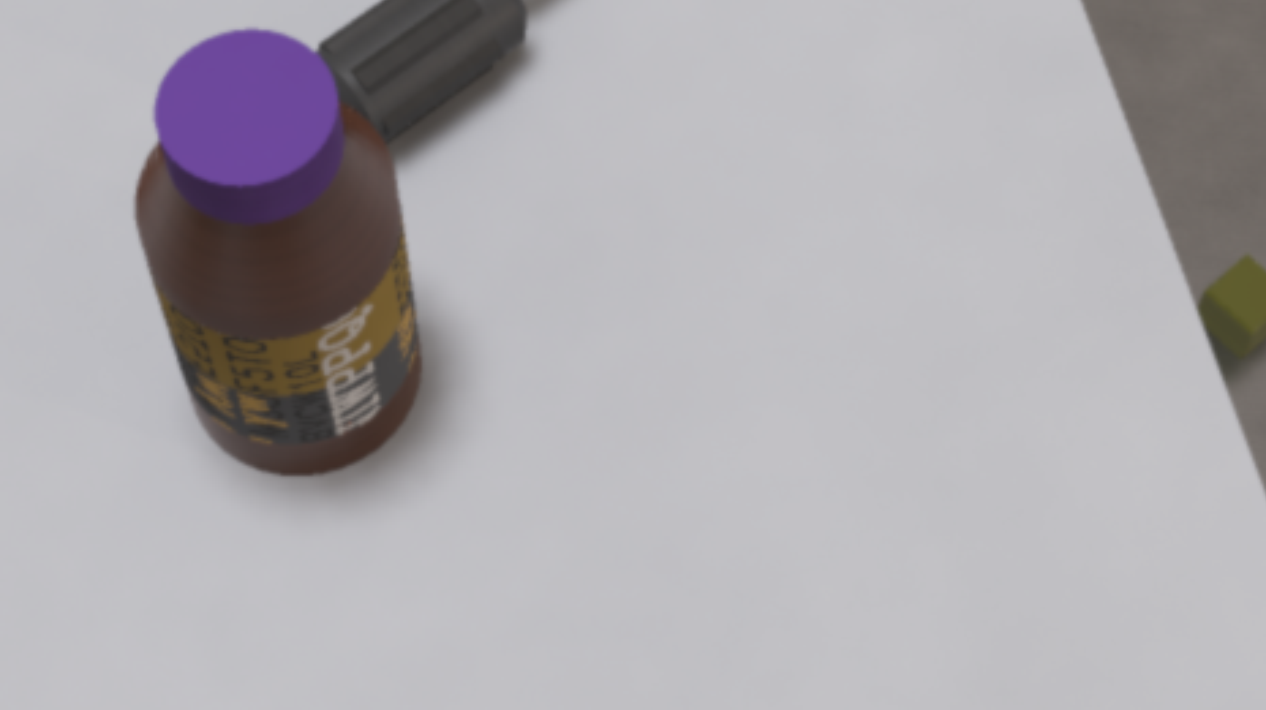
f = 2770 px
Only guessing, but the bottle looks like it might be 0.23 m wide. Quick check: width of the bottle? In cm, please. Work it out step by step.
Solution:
Depth: about 47.6 cm
Edges: (149, 272), (405, 233)
Size in pixels = sqrt((405 - 149)^2 + (272 - 233)^2) = 259 px
Actual size = depth * size in pixels / focal length = 47.6 * 259 / 2770 = 4.5 cm
